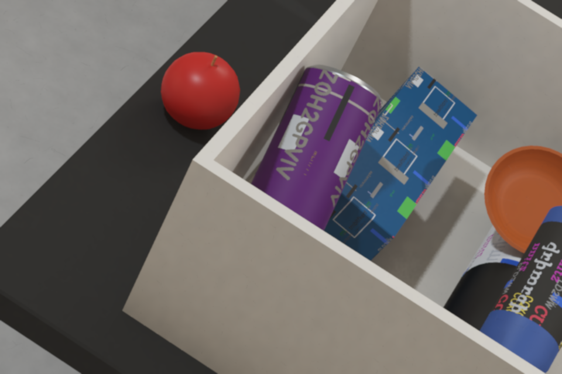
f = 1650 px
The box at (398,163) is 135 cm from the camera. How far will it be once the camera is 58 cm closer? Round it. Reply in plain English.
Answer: That comes to 77 cm.
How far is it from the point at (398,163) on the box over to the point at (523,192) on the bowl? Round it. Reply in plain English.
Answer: The Euclidean distance from the point at (398,163) on the box to the point at (523,192) on the bowl measures 10 cm.
